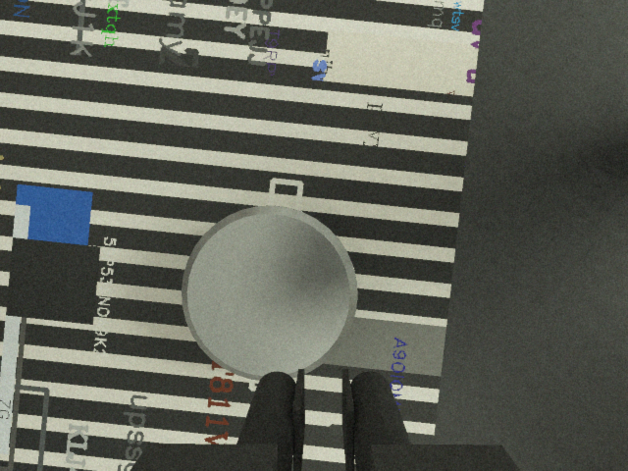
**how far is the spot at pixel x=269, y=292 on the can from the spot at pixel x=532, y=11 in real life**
20.8 cm

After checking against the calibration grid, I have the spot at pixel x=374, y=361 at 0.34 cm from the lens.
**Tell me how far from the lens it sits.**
I think there's been a mix-up: it looks like 23.1 cm, not 0.34 cm.

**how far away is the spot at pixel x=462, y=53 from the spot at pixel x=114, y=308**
23.9 cm

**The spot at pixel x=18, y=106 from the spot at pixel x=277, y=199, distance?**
15.2 cm

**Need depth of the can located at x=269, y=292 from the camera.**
19.5 cm

